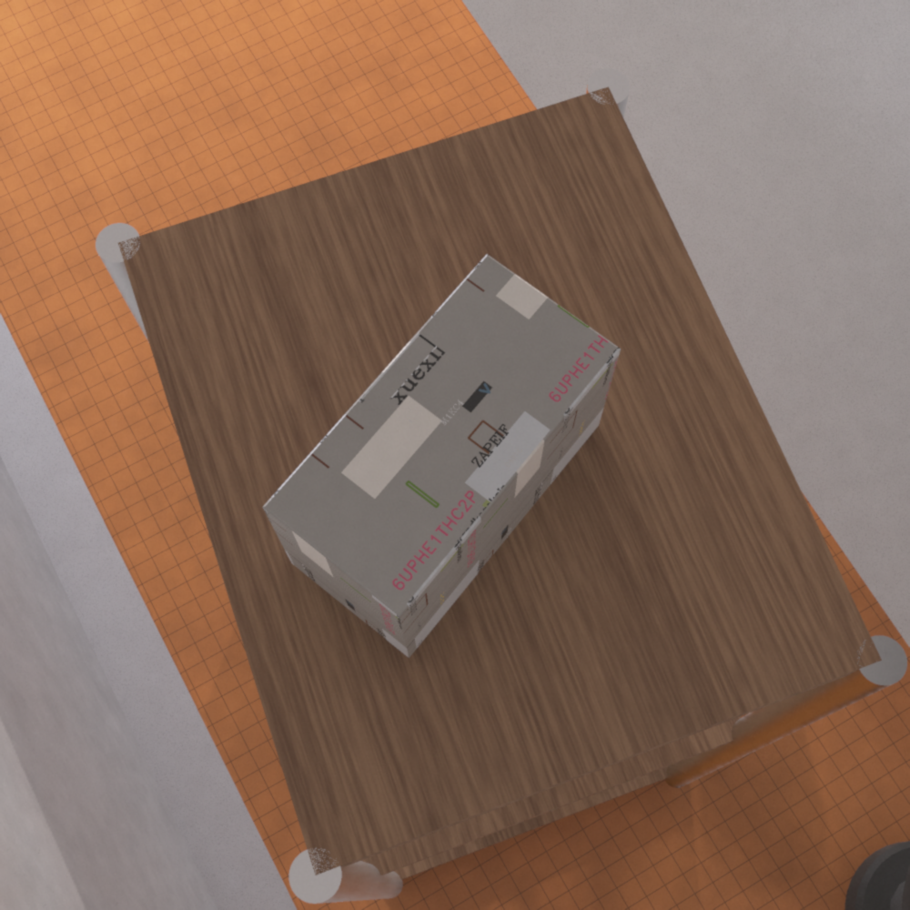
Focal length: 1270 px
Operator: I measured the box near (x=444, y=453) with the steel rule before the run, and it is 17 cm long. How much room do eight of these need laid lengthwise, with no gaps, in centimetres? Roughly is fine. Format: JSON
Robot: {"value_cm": 136}
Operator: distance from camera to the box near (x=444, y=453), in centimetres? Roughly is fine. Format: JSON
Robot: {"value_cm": 54}
